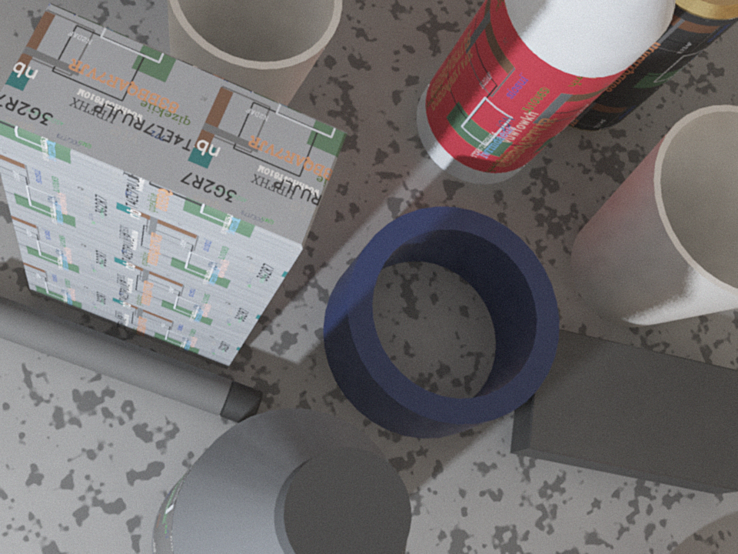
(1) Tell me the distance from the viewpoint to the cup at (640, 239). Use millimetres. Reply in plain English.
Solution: Along the camera's viewing axis, the cup at (640, 239) is 411 mm out.
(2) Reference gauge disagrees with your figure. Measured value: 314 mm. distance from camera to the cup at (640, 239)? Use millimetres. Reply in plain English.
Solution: The z-distance from the camera to the cup at (640, 239) is 314 mm.
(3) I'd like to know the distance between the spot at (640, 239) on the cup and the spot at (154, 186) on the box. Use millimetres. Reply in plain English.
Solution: The distance from the spot at (640, 239) on the cup to the spot at (154, 186) on the box is 177 mm.
